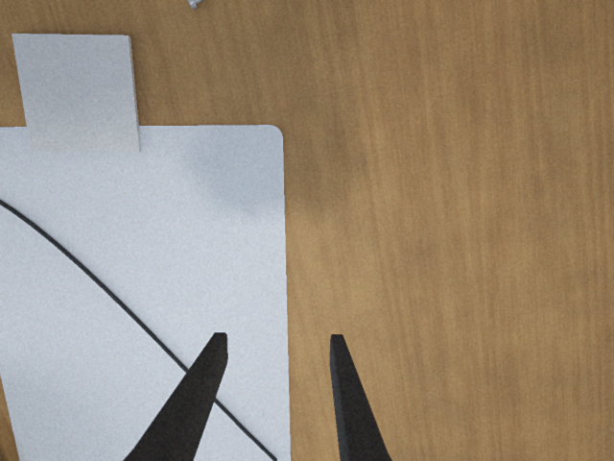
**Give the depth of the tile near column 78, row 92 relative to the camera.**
It's roughly 22.6 cm from the lens.

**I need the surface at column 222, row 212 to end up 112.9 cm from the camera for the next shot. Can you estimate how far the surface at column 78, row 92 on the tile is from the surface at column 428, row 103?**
Roughly 22.9 cm.

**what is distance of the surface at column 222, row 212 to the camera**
I'd estimate 25 cm.

